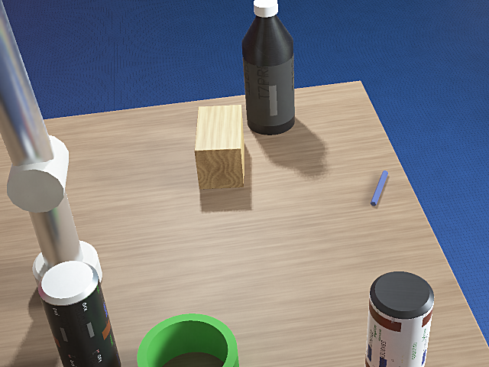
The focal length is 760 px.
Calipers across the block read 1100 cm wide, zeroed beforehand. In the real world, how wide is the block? I think there's been a mix-up: it looks like 6 cm, not 1100 cm.
